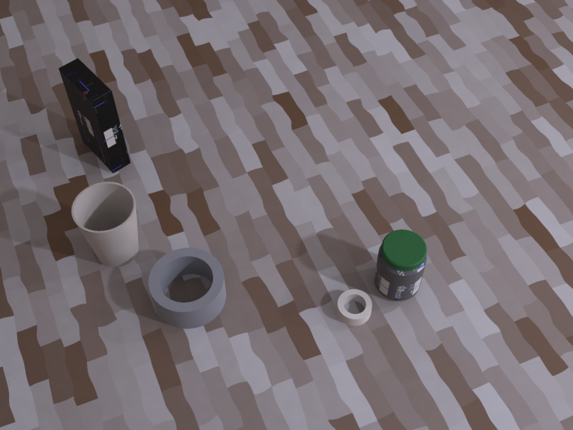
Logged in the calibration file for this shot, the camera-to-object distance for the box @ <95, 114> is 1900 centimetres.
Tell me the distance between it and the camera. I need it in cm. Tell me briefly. It looks closer to 113.1 centimetres, so I'd double-check that 1900 centimetres.
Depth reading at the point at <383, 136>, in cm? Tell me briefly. Close to 128.8 centimetres.
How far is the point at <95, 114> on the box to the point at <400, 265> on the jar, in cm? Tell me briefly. roughly 50.1 centimetres
